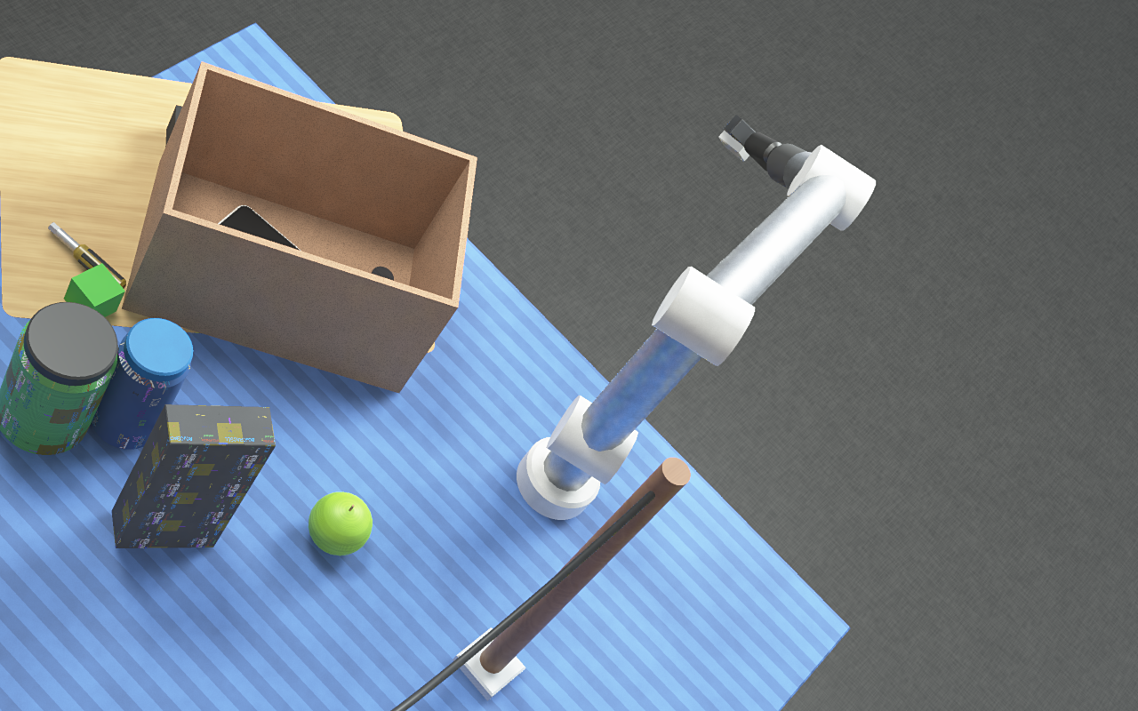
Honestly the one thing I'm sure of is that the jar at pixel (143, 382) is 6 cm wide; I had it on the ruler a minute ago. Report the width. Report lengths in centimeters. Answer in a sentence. For the jar at pixel (143, 382), the width is 6 cm.
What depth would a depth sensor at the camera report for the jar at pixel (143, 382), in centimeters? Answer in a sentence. Seen from the camera, the jar at pixel (143, 382) lies at a depth of 171 cm.
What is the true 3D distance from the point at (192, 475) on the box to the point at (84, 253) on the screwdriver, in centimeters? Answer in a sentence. A straight line from the point at (192, 475) on the box to the point at (84, 253) on the screwdriver would be 35 cm long.
